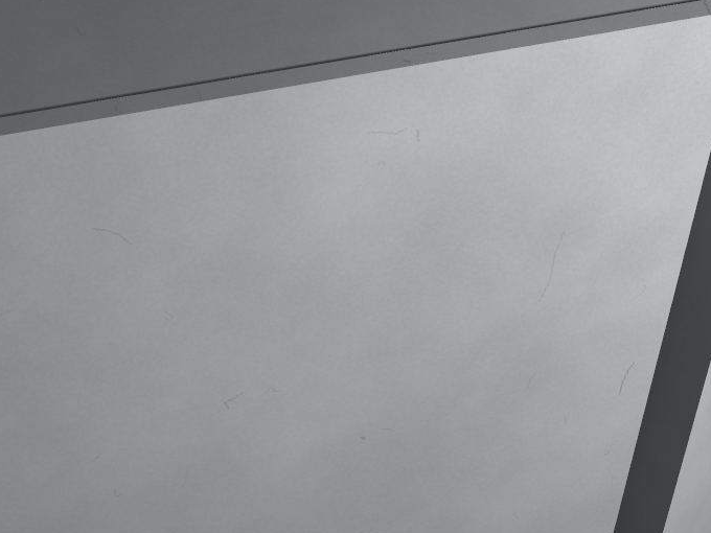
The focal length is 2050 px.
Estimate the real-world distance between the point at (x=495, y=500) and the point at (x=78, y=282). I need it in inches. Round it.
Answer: 6 inches.
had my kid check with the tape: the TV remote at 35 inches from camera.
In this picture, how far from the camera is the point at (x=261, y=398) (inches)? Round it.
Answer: 18 inches.
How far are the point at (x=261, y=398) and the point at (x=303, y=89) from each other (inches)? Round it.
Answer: 3 inches.
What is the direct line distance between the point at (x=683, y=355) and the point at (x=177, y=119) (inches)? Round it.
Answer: 6 inches.
